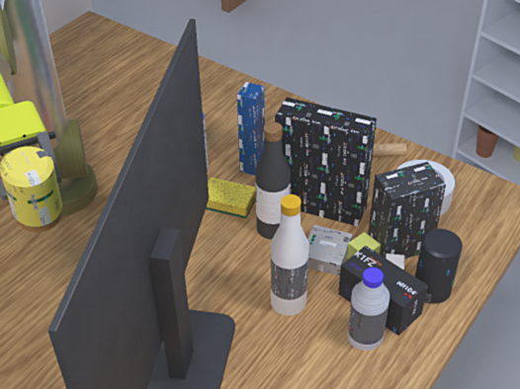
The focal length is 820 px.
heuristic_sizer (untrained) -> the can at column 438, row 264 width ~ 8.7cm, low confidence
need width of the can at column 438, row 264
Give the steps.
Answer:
Distance ≈ 132.7 cm
Endpoints: (417, 261), (456, 270)
Size in the image = √((456 - 417)² + (270 - 261)²) = 40 px
Physical size = distance · size in the image / focal length = 132.7 · 40 / 820 = 6.5 cm
